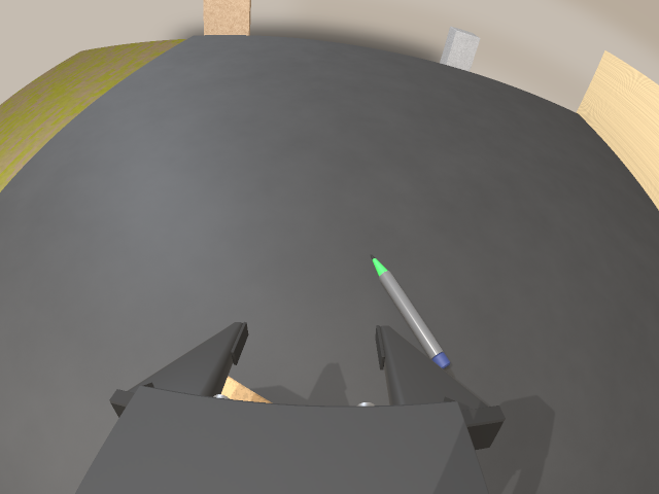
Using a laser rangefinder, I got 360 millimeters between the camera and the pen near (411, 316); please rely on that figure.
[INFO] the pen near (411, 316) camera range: 360 millimeters
